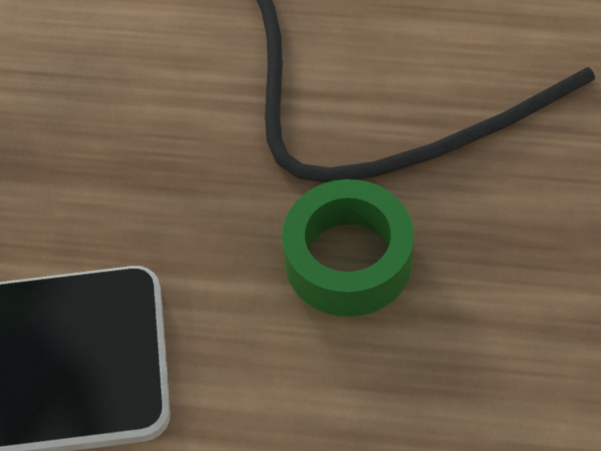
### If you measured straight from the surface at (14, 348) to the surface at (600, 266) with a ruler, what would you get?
0.22 m

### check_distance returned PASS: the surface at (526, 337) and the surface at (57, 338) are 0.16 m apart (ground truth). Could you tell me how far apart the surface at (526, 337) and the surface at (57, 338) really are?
0.16 m

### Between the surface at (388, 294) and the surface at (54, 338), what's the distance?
0.115 m

